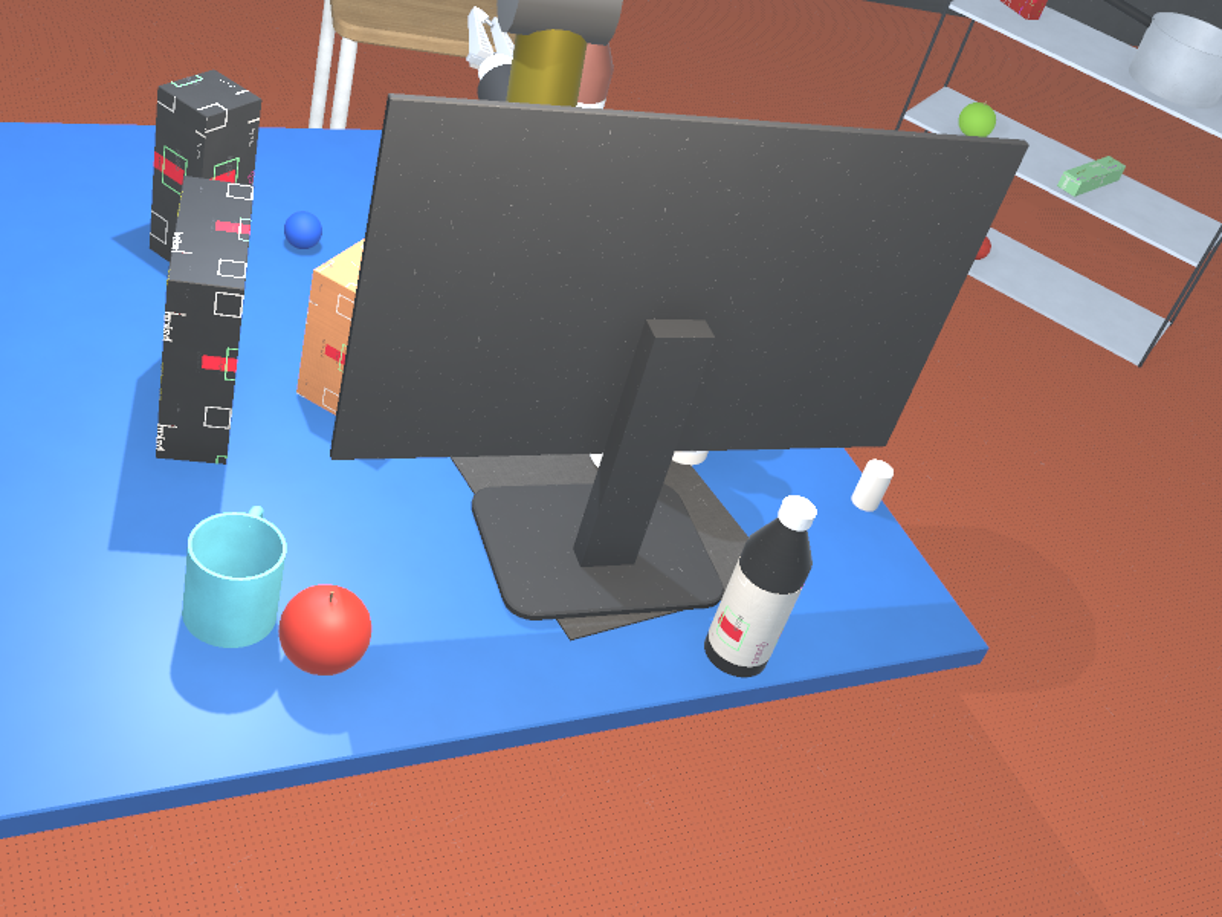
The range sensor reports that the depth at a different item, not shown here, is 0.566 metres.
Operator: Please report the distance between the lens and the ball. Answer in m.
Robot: 1.643
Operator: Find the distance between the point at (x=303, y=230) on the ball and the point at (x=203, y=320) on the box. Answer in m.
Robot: 0.401
